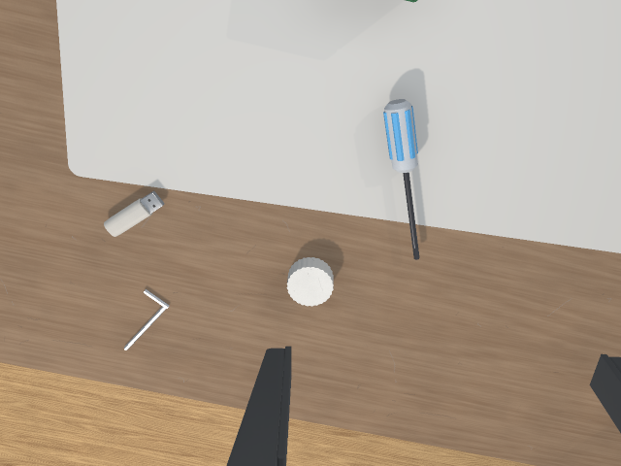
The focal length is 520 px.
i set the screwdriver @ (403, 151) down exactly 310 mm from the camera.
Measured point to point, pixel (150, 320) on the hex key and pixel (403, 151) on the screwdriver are 224 mm apart.
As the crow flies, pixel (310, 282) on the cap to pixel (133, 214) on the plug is 127 mm.
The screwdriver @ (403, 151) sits 310 mm from the camera.
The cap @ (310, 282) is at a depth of 356 mm.
